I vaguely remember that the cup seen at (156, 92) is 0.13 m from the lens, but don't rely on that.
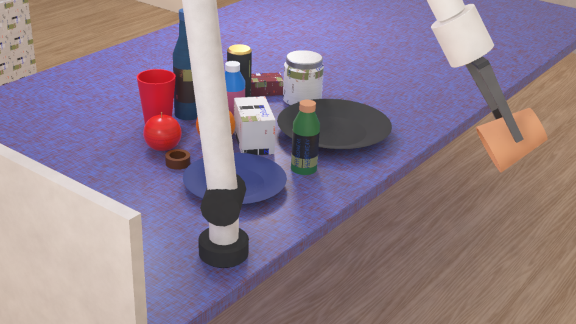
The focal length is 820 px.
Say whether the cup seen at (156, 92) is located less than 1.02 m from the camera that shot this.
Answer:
Nope.
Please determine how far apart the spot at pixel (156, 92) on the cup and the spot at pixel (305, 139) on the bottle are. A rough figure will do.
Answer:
0.34 m.
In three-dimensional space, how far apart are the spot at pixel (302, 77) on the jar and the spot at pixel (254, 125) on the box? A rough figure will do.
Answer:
0.24 m.
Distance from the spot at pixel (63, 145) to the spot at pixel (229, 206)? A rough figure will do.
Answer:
0.54 m.
